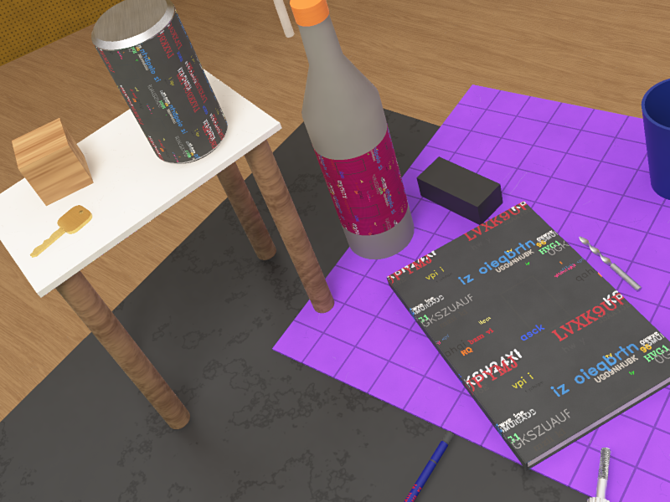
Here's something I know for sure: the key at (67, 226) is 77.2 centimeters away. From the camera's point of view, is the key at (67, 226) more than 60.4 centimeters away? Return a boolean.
true
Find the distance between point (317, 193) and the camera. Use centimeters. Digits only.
115.9
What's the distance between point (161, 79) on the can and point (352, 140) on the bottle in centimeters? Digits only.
25.1
